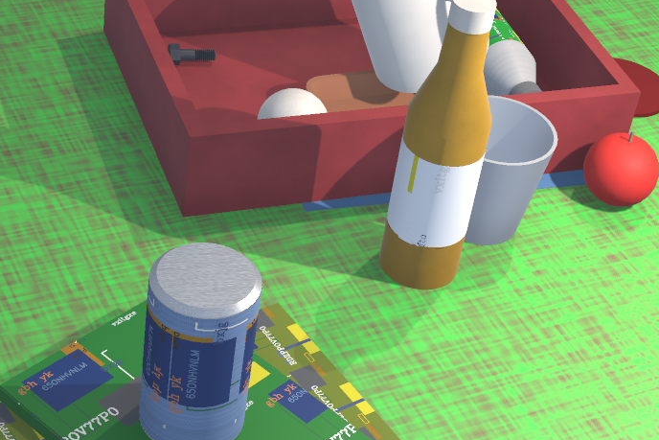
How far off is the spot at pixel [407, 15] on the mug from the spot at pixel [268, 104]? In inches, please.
5 inches.
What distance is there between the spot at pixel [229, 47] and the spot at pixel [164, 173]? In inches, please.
7 inches.
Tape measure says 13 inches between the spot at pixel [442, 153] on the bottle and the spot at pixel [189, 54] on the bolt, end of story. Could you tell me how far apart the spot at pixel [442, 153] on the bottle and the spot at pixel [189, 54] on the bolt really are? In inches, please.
13 inches.
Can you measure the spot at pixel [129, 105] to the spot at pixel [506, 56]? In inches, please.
12 inches.
